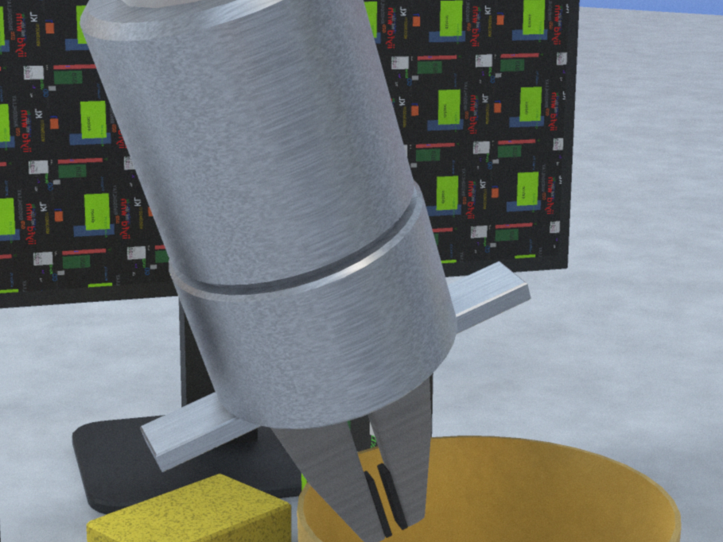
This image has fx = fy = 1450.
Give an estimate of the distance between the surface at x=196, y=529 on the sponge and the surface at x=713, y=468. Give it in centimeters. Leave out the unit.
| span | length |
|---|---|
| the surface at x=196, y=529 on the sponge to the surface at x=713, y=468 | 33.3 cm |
33.3
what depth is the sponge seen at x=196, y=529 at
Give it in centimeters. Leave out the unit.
70.8
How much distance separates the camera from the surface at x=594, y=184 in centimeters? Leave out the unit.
170
